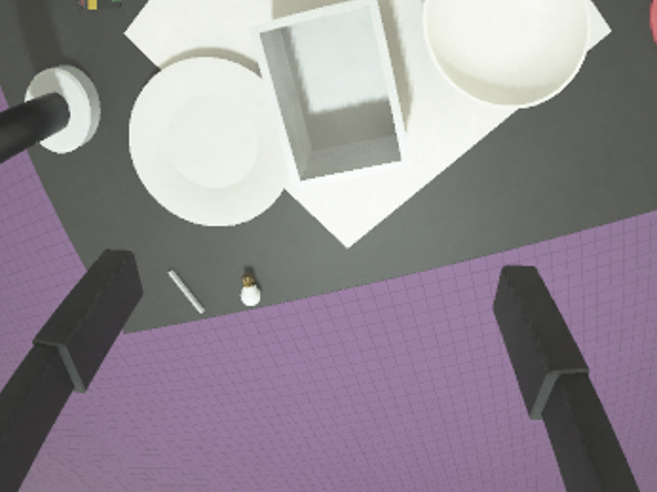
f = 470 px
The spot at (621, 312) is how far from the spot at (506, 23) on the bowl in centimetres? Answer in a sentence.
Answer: Going straight from the spot at (506, 23) on the bowl to the spot at (621, 312) covers 132.1 cm.
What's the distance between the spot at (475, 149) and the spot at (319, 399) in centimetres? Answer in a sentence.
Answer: The direct distance between the spot at (475, 149) and the spot at (319, 399) works out to 134.3 cm.
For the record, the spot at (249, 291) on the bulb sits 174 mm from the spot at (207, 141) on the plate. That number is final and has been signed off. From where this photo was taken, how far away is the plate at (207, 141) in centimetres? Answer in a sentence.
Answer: In camera coordinates, the plate at (207, 141) has a depth of 45.6 cm.
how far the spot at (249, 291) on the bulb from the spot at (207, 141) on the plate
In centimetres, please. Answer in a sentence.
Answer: A straight line from the spot at (249, 291) on the bulb to the spot at (207, 141) on the plate would be 17.4 cm long.
